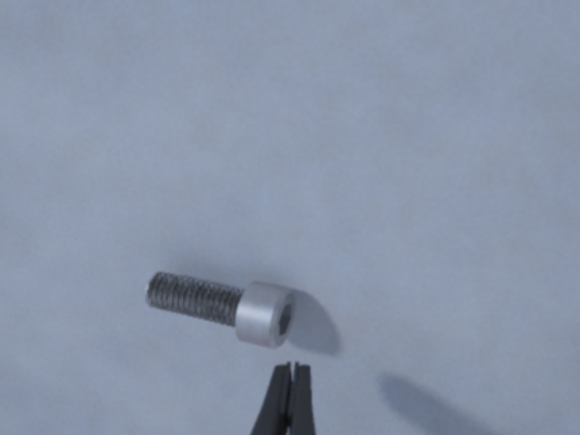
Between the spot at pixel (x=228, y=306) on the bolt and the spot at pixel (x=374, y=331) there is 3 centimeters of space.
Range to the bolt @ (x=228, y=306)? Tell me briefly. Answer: 13.7 centimeters from the camera.
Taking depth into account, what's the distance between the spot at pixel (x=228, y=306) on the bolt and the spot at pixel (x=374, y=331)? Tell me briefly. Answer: It comes to 3 centimeters.
